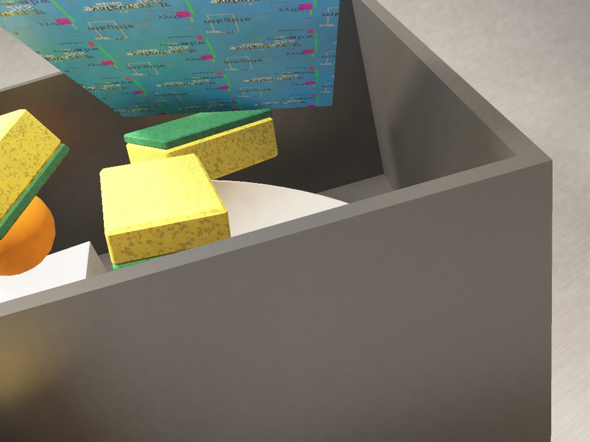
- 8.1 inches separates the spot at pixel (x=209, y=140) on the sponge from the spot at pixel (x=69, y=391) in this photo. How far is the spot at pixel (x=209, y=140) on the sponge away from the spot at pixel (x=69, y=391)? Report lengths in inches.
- I'll go with the given 8.1 inches.
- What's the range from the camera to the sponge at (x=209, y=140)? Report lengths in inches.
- 15.4 inches.
